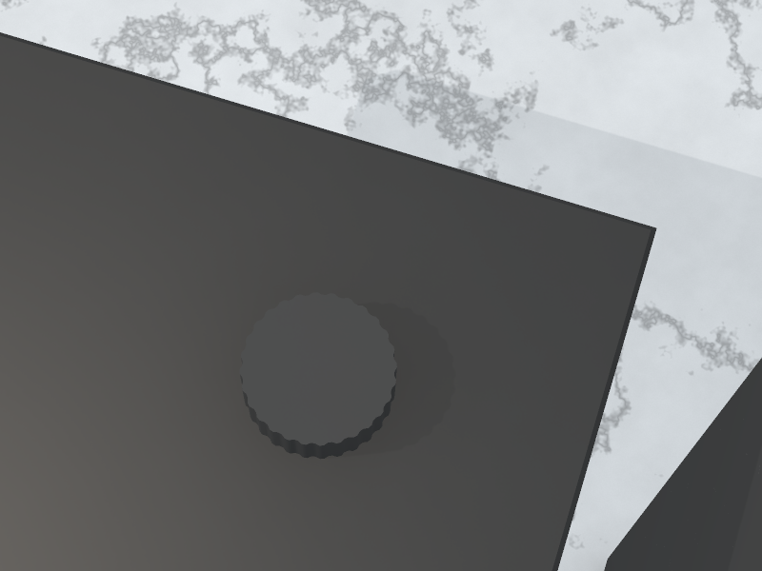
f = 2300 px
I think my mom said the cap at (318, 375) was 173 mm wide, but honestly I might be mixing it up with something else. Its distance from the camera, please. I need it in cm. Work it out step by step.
True size ≈ 5.4 cm
Endpoints: (240, 370), (395, 380)
Apparent size = sqrt((395 - 240)^2 + (380 - 370)^2) = 155 px
Distance = focal length * true size / apparent size = 2300 * 5.4 / 155 = 80.1 cm
